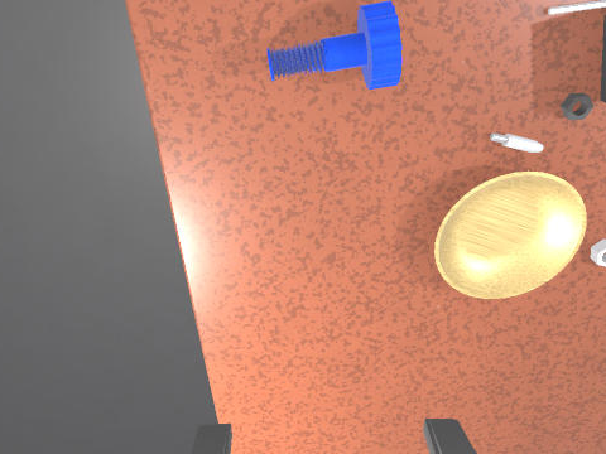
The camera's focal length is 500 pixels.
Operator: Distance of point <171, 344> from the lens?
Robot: 127.7 cm
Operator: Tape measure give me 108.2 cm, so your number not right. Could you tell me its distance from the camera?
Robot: 108.2 cm
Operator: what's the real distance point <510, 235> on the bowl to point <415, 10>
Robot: 16.1 cm
